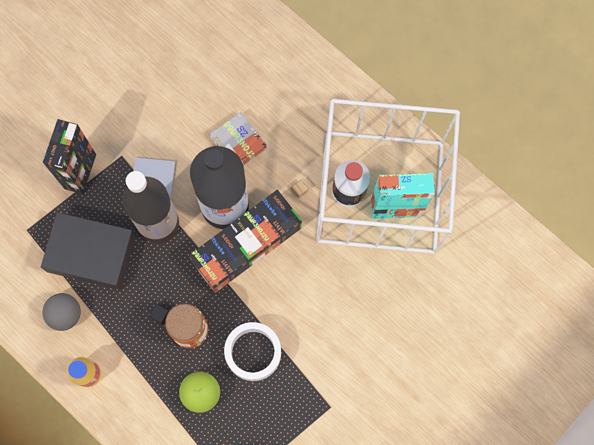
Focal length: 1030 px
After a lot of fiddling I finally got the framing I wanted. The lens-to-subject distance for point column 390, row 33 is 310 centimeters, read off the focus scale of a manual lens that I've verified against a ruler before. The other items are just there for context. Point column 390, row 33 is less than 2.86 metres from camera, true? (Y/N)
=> N
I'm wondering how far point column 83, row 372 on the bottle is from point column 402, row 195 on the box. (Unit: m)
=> It comes to 0.72 metres.
